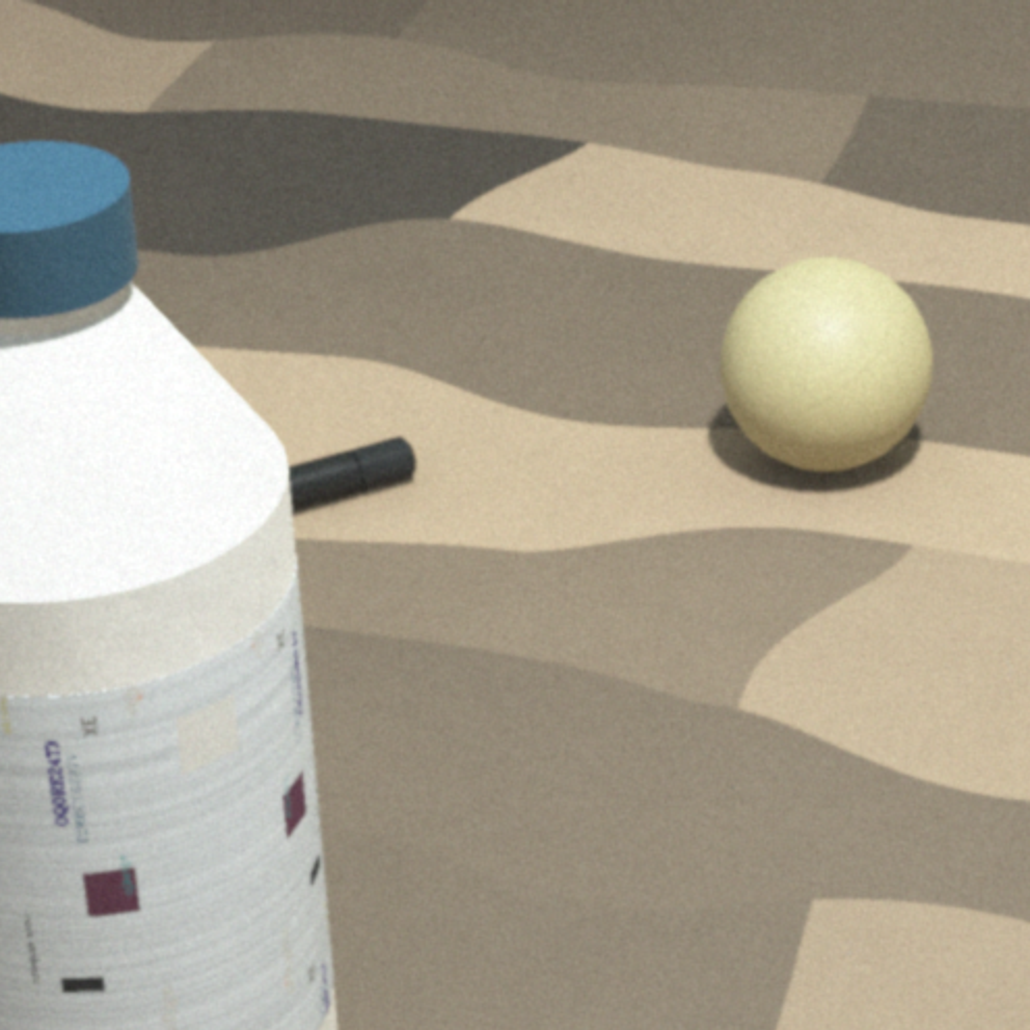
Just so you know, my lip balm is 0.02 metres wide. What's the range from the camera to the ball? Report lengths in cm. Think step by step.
Actual size ≈ 4.2 cm
Opposite edges: (751, 290), (900, 439)
Size in the image = sqrt((900 - 751)^2 + (439 - 290)^2) = 211 px
Focal length ≈ 3760 px
Distance from the camera = focal length * actual size / size in the image = 3760 * 4.2 / 211 = 74.8 cm
